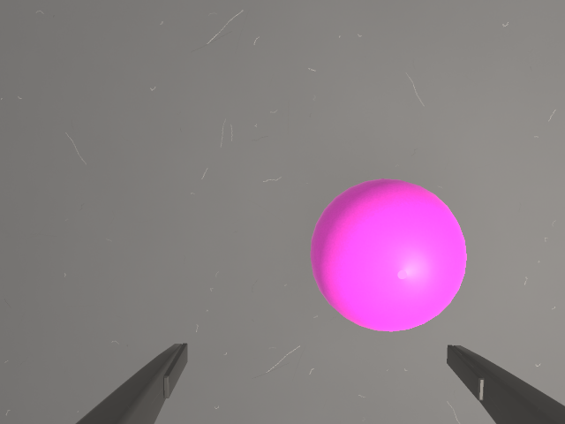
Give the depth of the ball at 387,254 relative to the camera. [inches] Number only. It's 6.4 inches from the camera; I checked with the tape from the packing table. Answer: 6.4
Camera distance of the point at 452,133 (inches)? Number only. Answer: 8.6
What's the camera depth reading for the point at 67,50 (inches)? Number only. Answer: 8.7
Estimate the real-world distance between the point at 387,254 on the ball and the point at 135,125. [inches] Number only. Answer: 5.6
